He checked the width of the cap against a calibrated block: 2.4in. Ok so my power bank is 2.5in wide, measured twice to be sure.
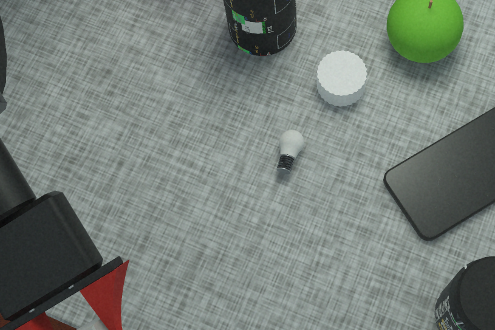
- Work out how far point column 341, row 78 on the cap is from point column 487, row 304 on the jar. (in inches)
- 13.6in.
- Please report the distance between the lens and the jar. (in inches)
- 32in.
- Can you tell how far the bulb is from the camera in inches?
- 39.3in.
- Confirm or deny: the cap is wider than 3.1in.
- No.
